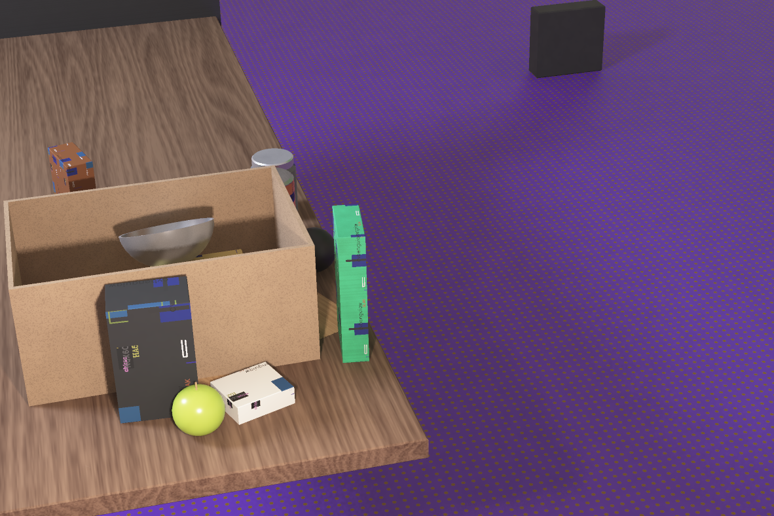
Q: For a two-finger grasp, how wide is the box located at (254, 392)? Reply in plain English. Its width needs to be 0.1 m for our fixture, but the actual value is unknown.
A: The box located at (254, 392) has a width of 0.08 m.
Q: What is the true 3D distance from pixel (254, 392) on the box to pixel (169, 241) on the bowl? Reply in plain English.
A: Between pixel (254, 392) on the box and pixel (169, 241) on the bowl, the distance is 0.25 m.
